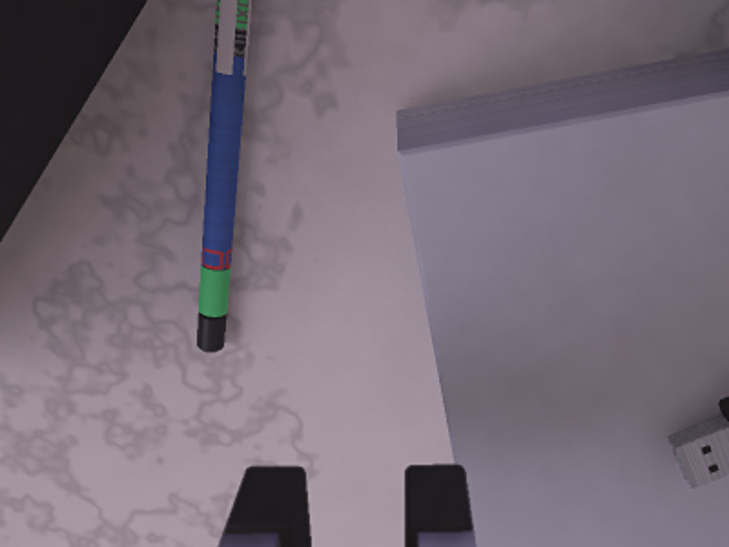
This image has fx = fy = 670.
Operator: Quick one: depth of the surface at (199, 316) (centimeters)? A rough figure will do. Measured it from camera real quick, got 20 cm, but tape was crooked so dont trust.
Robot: Somewhere near 18 cm.
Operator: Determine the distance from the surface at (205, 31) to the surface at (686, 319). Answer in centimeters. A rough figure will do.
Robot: About 12 cm.
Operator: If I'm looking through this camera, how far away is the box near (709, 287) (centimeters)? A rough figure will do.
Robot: That's 12 cm.
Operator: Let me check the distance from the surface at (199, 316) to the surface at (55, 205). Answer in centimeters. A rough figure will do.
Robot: ~4 cm
